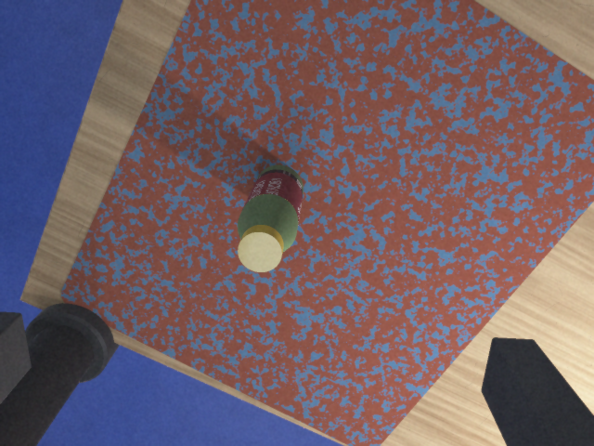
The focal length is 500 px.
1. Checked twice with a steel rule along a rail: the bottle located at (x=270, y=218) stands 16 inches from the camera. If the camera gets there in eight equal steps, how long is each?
2 inches.
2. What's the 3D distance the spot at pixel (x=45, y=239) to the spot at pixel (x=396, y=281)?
15.9 inches.
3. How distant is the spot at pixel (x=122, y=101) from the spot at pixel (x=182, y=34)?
3.7 inches.
